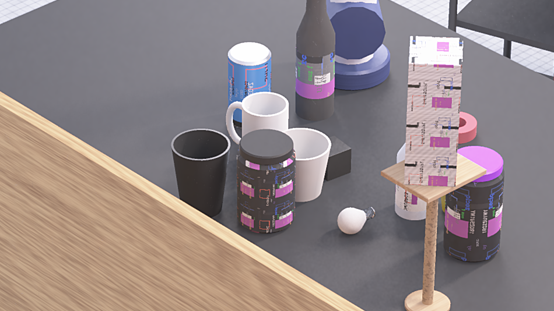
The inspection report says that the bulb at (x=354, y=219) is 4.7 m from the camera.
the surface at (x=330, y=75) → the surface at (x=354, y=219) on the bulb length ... 0.43 m.
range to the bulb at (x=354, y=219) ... 4.7 m.
